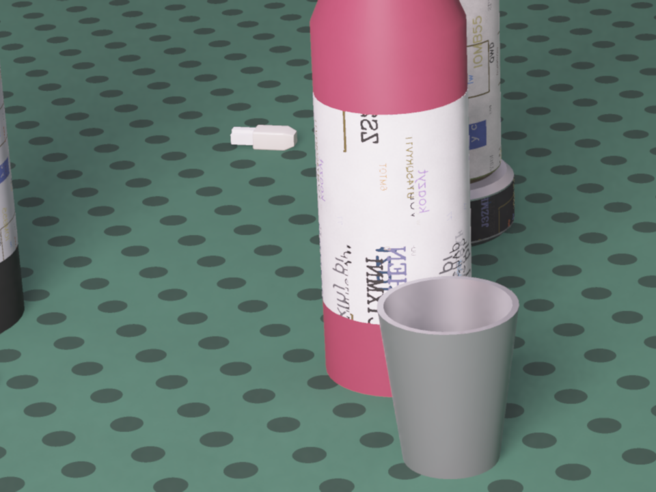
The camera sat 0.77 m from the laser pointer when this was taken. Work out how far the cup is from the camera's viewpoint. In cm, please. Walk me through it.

Physical size ≈ 5.5 cm
Endpoints: (389, 377), (509, 377)
Size in the image = 509 − 389 = 120 px
Focal length ≈ 2290 px
Distance from the camera = focal length × physical size ÷ size in the image = 2290 × 5.5 ÷ 120 = 105.0 cm
